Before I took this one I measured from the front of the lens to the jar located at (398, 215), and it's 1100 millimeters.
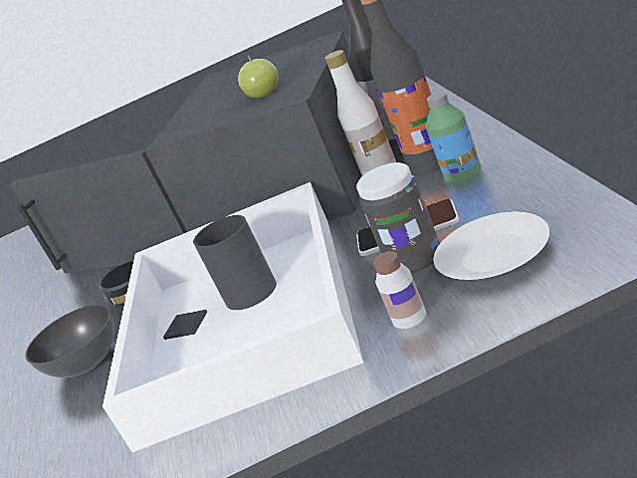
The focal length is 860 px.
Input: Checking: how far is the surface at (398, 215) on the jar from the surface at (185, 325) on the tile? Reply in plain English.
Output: I get 364 millimeters.
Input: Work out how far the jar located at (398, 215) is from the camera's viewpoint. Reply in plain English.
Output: 1100 millimeters.
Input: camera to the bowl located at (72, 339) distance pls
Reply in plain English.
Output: It's 1320 millimeters away.
